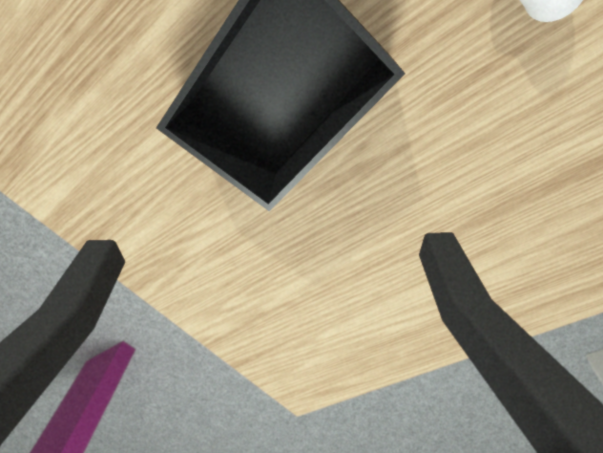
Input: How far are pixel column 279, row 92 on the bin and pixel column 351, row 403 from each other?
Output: Around 192.8cm
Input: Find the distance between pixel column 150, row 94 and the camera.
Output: Around 28.4cm
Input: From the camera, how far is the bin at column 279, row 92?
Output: Around 27.5cm
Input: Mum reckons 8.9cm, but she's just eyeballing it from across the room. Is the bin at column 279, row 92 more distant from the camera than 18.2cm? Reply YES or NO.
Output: YES
